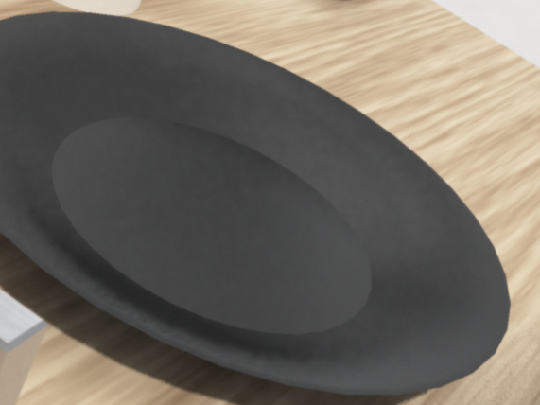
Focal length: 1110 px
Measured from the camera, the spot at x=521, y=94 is 70.2cm away.
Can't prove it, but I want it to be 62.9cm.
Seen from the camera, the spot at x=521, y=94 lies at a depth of 70.2cm.
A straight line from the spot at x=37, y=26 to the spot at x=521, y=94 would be 36.1cm long.
